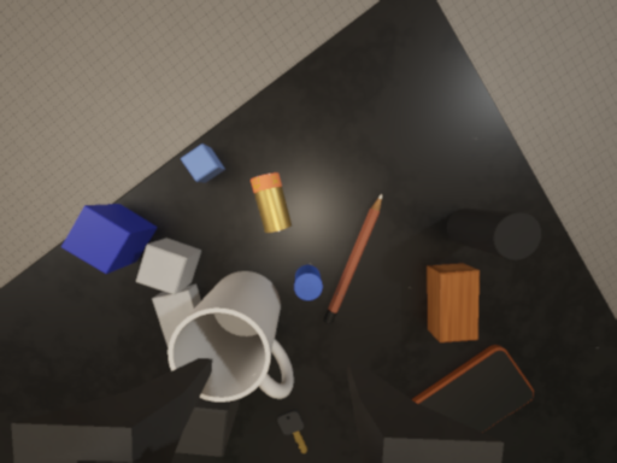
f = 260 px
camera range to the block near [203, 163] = 8.9 inches
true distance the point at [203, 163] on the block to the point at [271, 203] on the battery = 2.7 inches
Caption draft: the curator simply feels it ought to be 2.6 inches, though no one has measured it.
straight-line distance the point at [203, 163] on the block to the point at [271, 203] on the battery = 2.7 inches
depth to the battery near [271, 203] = 9 inches
